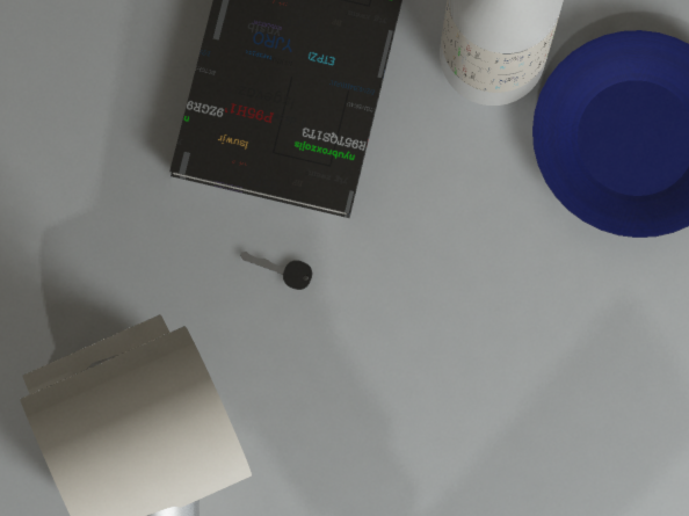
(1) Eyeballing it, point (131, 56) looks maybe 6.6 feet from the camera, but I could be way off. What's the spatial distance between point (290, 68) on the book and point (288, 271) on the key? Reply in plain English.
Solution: The direct distance between point (290, 68) on the book and point (288, 271) on the key works out to 0.5 feet.
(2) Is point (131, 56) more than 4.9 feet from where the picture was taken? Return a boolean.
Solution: true
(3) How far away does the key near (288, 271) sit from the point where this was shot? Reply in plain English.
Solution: The key near (288, 271) has a depth from the camera of 7.5 feet.
